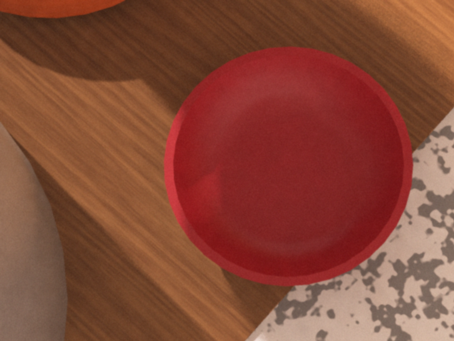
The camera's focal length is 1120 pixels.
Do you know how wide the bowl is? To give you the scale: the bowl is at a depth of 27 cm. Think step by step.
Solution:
Distance from the camera ≈ 27.0 cm (your figure)
Opposite edges: (174, 215), (401, 117)
Size in pixels = √((401 - 174)² + (215 - 117)²) = 247 px
Real size = distance from the camera × size in pixels / focal length = 27.0 × 247 / 1120 = 6.0 cm
